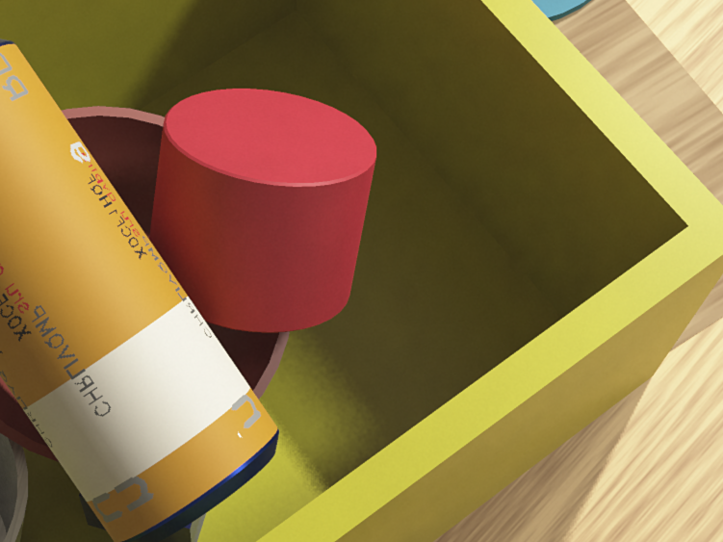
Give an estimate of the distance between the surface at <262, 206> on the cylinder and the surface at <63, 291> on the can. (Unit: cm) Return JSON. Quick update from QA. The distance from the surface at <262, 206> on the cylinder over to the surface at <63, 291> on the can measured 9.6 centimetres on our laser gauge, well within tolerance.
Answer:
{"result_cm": 9.6}
